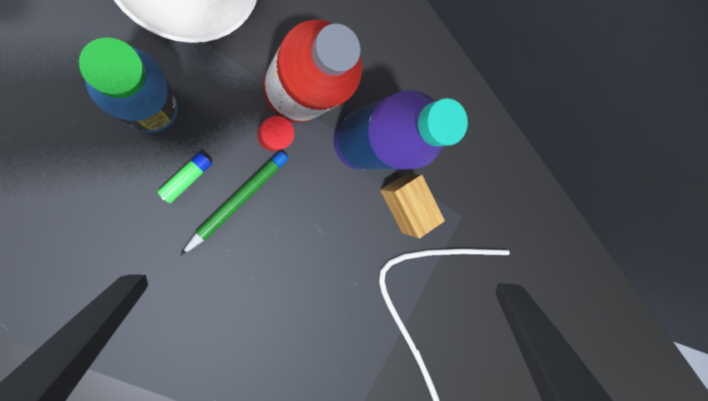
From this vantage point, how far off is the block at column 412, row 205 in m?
0.394

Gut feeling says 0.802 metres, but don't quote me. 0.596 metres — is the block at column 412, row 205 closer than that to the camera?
yes

